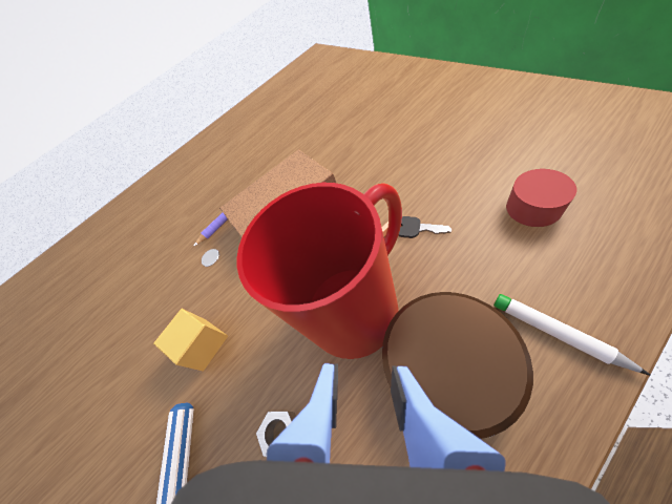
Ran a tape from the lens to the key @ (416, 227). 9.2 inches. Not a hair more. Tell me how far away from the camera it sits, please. 9.2 inches.
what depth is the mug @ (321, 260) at About 8.2 inches.
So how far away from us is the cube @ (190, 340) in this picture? About 7.9 inches.
